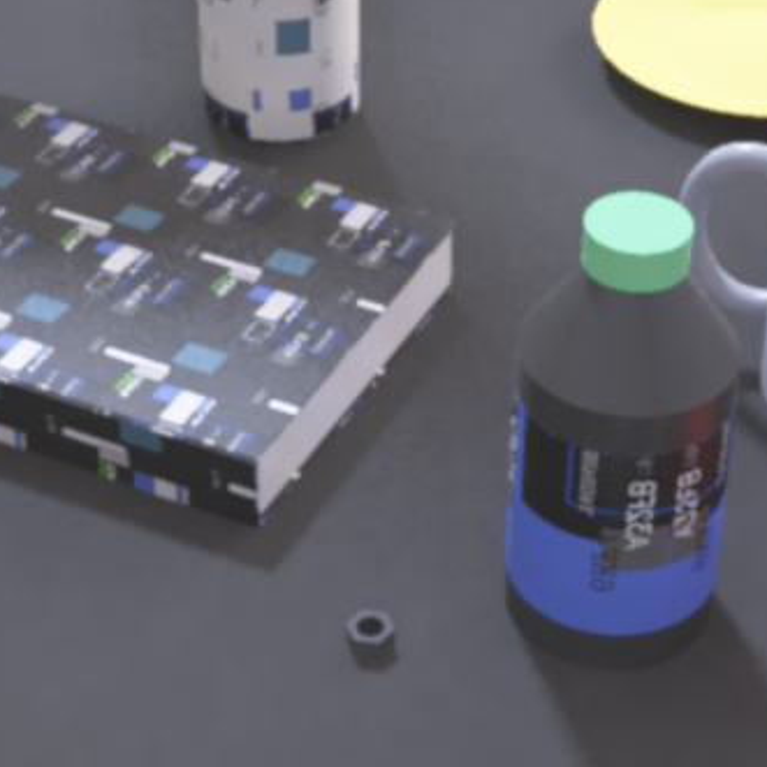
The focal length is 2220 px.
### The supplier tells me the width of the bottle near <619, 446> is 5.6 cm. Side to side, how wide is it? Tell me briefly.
From what you told me, 5.6 cm.

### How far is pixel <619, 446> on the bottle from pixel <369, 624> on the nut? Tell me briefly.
9.8 cm

